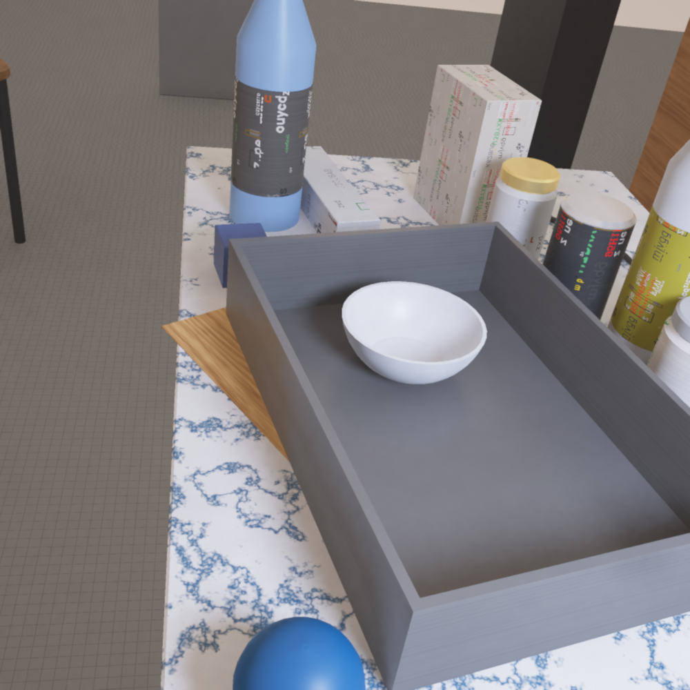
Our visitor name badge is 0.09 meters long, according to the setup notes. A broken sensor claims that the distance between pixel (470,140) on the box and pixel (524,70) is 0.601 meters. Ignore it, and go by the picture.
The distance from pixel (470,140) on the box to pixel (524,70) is 0.997 meters.
